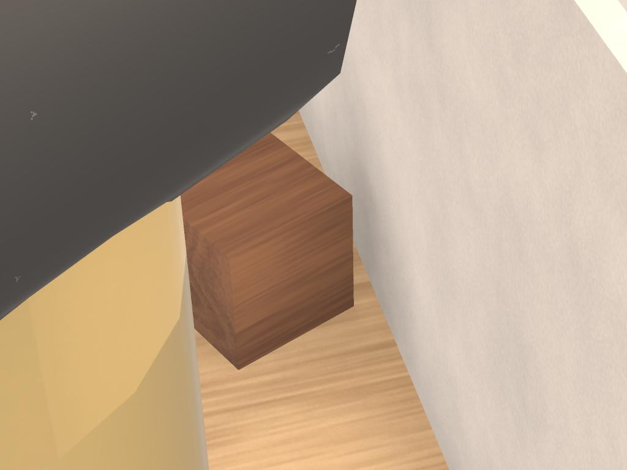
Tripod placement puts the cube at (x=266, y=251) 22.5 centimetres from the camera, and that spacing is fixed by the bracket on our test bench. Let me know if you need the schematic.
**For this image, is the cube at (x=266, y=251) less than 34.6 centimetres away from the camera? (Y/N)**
Y.

